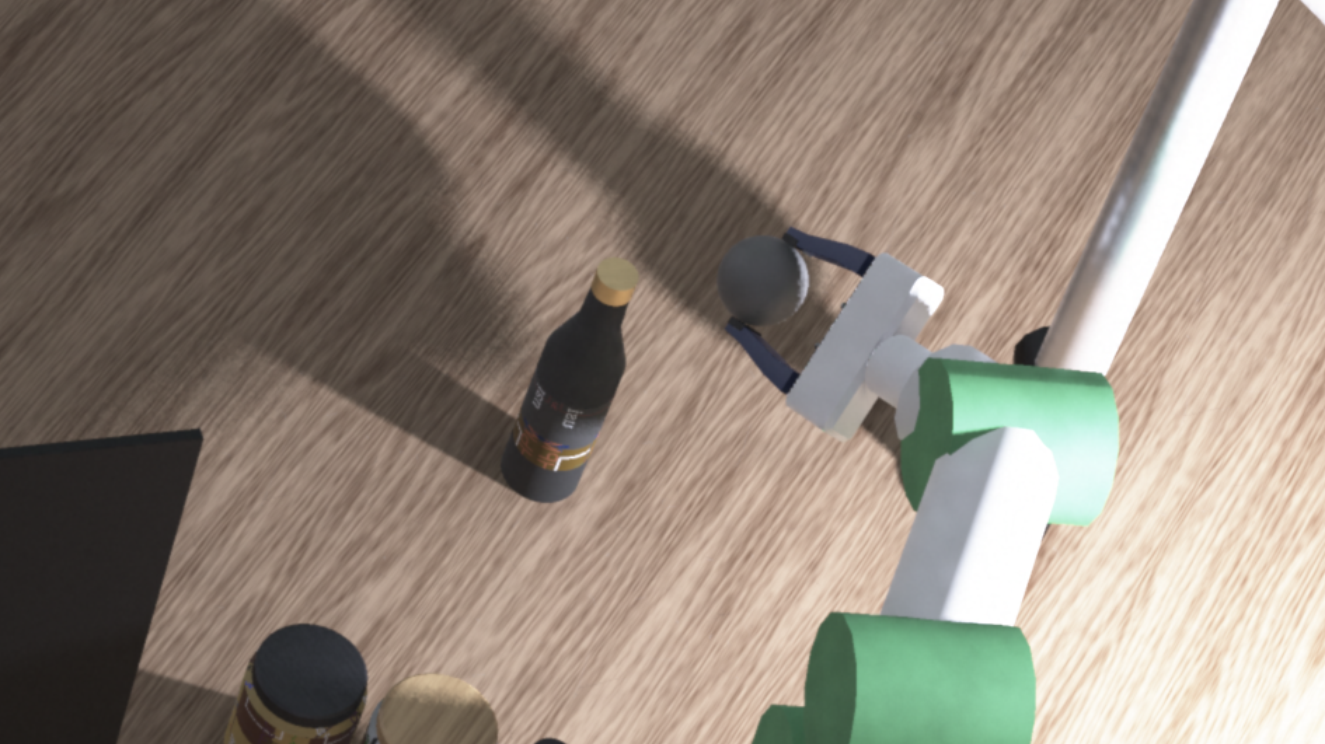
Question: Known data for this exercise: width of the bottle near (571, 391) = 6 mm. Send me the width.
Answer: Roughly 6 cm. The 6 mm figure must have the wrong number or unit.

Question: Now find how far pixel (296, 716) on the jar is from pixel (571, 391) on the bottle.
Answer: ~35 cm

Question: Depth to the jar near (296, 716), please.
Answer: That's 278 cm.

